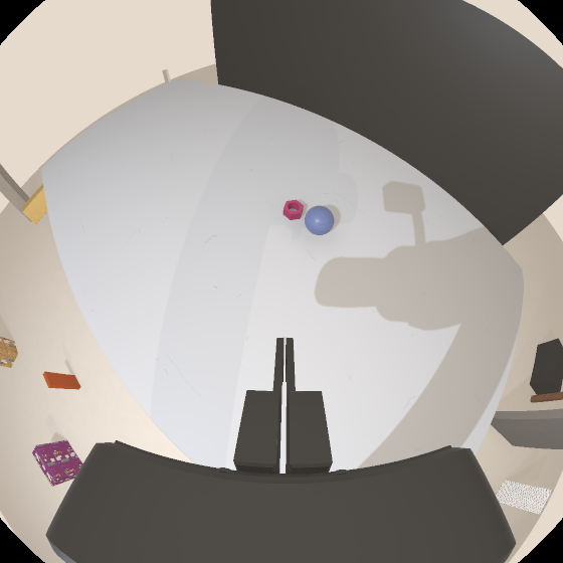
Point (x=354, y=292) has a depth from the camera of 10.9 inches.
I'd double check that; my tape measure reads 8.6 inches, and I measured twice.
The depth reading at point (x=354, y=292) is 8.6 inches.
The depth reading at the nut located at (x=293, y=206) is 9.9 inches.
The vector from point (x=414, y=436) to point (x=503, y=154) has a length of 20.5 inches.
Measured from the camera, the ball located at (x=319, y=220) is 8.5 inches away.
